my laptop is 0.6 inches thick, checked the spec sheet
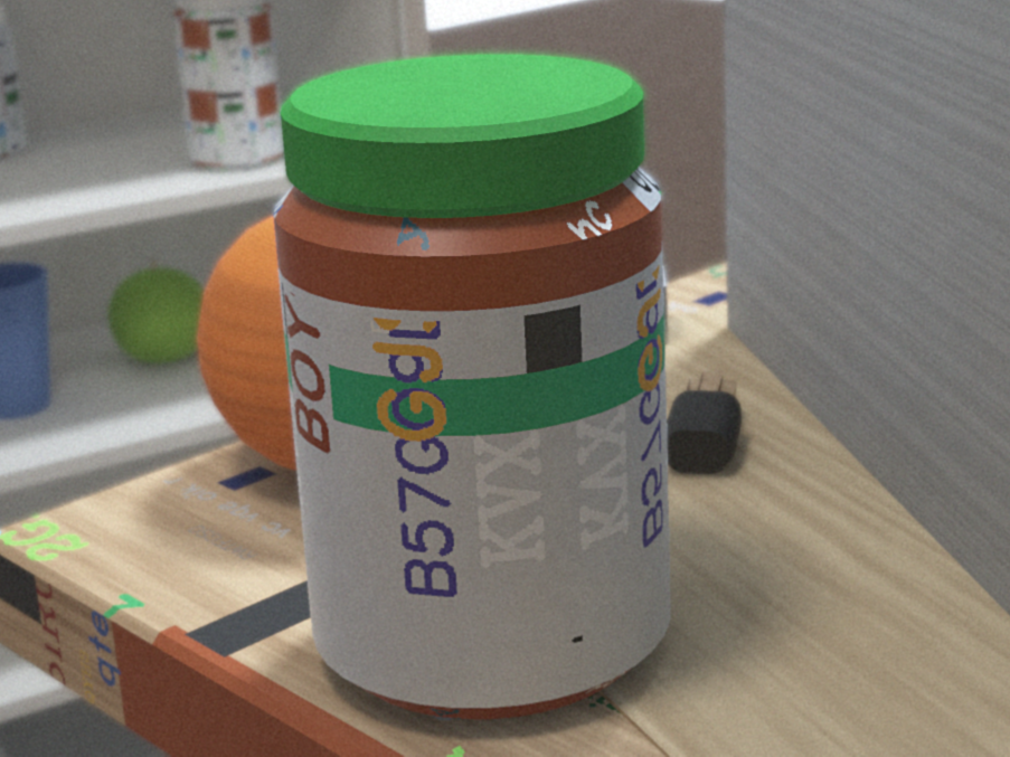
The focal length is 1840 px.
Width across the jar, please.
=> 2.6 inches
